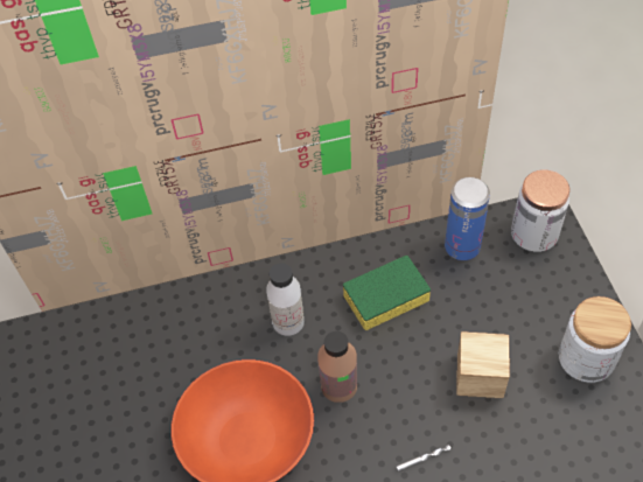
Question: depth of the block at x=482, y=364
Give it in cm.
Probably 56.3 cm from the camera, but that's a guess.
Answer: 111.7 centimeters

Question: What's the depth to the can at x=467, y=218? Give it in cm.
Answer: 120.1 centimeters

